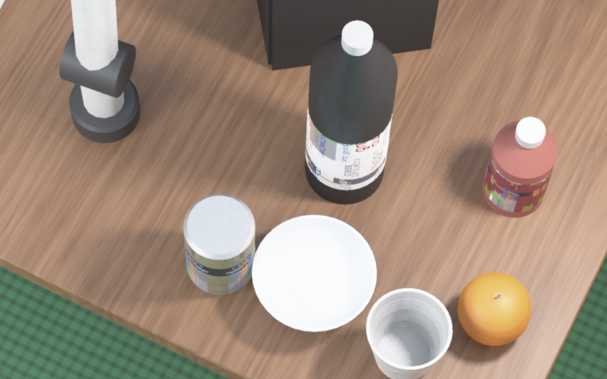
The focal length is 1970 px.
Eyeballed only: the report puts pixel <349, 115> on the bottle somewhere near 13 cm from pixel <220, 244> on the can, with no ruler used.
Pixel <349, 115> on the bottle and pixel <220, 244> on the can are 20 cm apart.
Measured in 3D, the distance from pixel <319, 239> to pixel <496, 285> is 20 cm.
